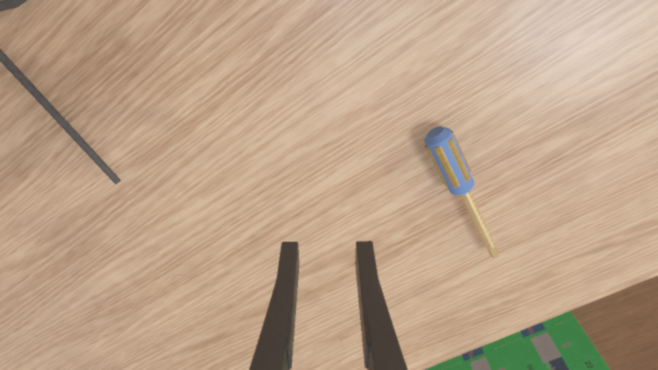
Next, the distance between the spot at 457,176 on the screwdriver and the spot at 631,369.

2.16 m.

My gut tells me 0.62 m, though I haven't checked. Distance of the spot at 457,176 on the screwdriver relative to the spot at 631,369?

2.16 m.

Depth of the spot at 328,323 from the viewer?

0.314 m.

